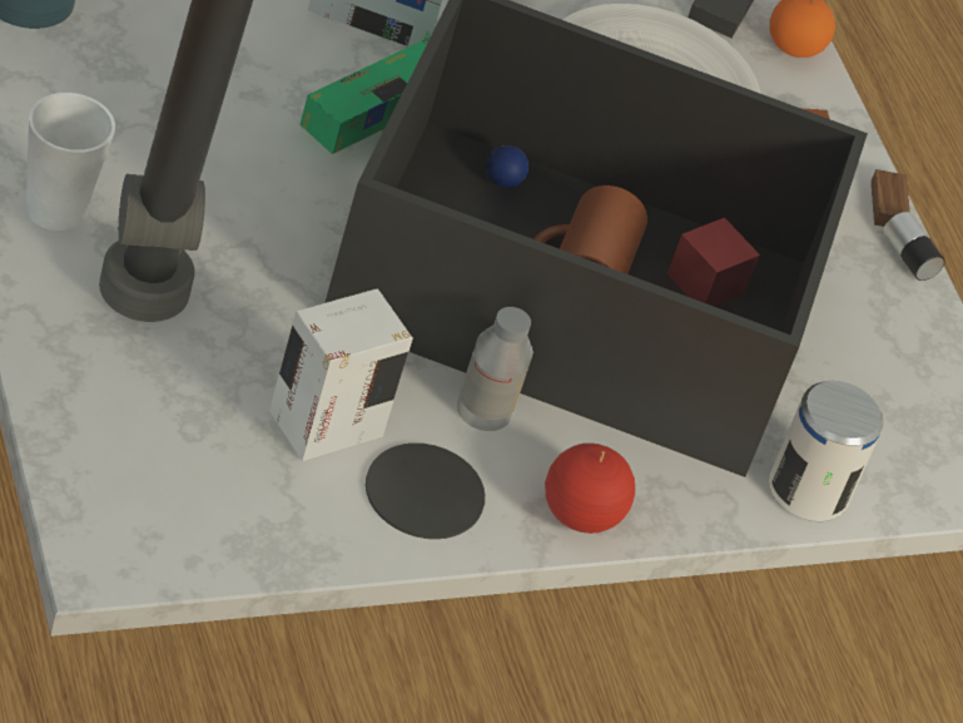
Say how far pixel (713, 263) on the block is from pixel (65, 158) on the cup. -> I get 0.59m.
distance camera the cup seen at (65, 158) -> Looks like 2.87m.
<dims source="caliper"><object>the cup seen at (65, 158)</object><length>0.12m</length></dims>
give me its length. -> It's 0.12m long.
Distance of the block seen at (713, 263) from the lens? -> Depth: 3.02m.
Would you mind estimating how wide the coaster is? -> 0.1m
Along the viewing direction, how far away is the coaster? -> 2.81m.
